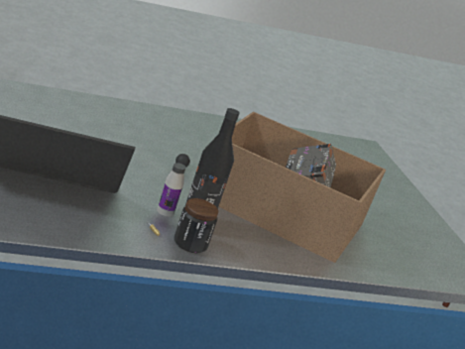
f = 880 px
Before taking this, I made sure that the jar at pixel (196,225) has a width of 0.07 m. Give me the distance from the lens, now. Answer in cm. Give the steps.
Actual span = 7.0 cm (from the question)
Endpoints: (180, 220), (213, 231)
Span in pixels = √((213 - 180)² + (231 - 220)²) = 35 px
Depth = focal length × actual span / span in pixels = 880 × 7.0 / 35 = 176.0 cm
